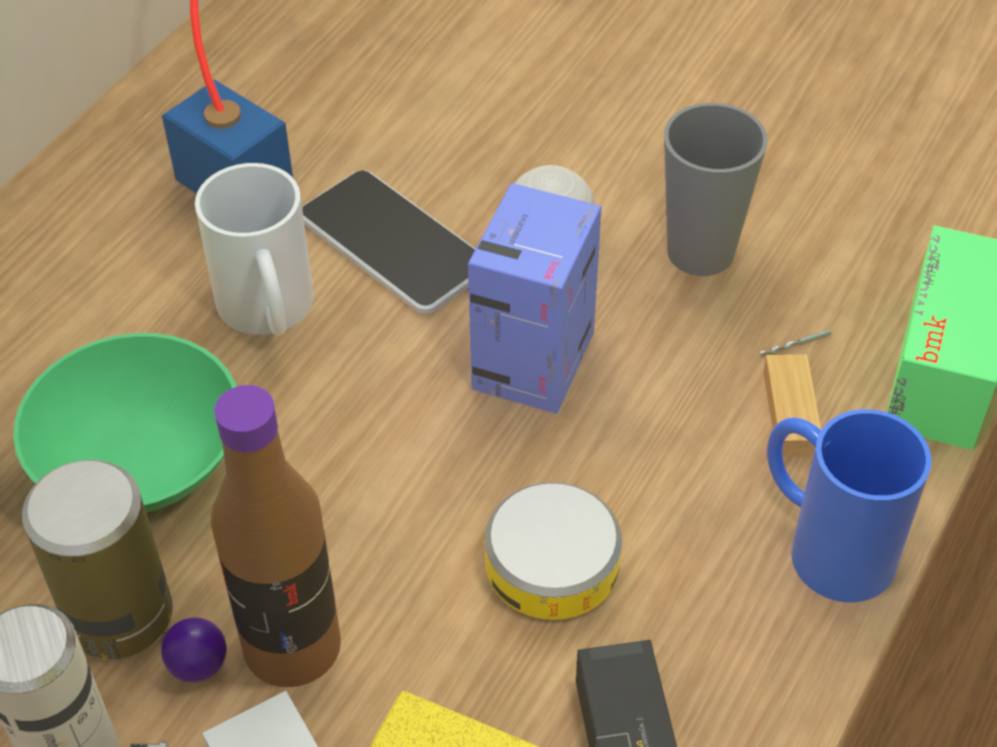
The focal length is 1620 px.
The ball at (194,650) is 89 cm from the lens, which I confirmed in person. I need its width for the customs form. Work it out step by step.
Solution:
Depth = 89.0 cm (as stated)
Opposite edges: (170, 673), (217, 626)
Apparent size = sqrt((217 - 170)**2 + (673 - 626)**2) = 66 px
True size = depth * apparent size / focal length = 89.0 * 66 / 1620 = 3.6 cm
